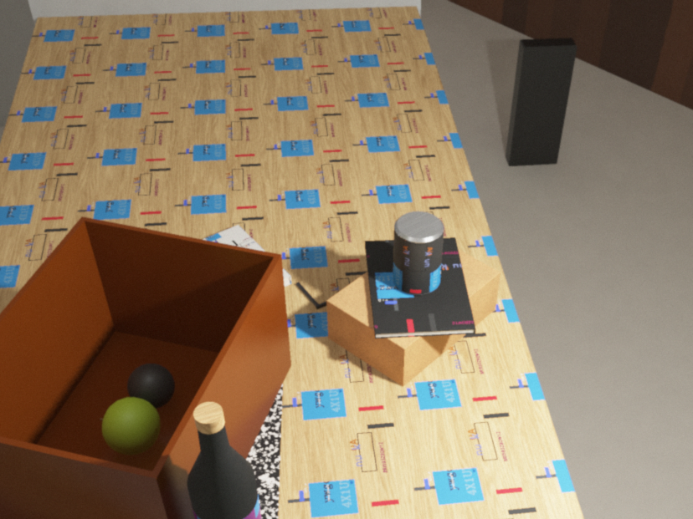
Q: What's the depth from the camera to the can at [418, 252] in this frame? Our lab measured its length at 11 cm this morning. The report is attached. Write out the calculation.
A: Actual size ≈ 11.0 cm (given)
Edges: (415, 294), (419, 212)
Size in pixels = sqrt((419 - 415)^2 + (294 - 212)^2) = 82 px
Focal length ≈ 910 px
Distance = focal length * actual size / size in pixels = 910 * 11.0 / 82 = 122.1 cm
